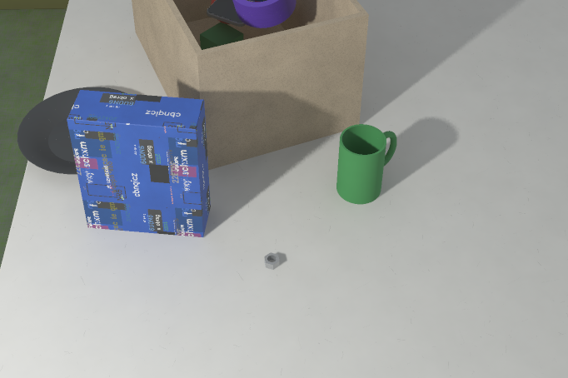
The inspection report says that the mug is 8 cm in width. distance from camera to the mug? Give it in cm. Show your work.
Physical size = 8.0 cm (from the question)
Endpoints: (338, 157), (383, 170)
Size in the image = √((383 − 338)² + (170 − 157)²) = 47 px
Focal length ≈ 890 px
Distance = focal length × physical size / size in the image = 890 × 8.0 / 47 = 151.5 cm
